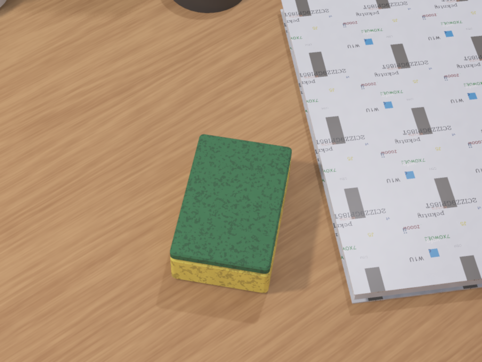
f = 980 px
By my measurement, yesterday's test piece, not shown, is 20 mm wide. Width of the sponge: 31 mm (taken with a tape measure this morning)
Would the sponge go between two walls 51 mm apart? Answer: Yep.
